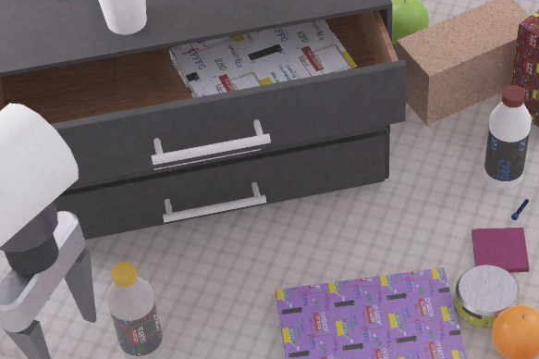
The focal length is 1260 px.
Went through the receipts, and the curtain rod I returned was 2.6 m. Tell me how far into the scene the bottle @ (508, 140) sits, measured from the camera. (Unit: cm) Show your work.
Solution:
Real span ≈ 5.5 cm
Edges: (488, 134), (527, 139)
Span in the image = √((527 - 488)² + (139 - 134)²) = 39 px
Distance = focal length × real span / span in the image = 1260 × 5.5 / 39 = 177.7 cm
